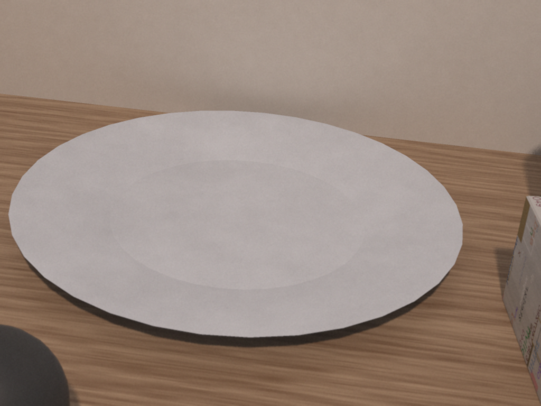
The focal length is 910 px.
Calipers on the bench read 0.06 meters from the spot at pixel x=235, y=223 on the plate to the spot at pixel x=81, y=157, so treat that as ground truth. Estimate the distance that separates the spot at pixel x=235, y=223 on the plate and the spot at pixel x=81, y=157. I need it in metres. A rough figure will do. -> 0.06 meters.
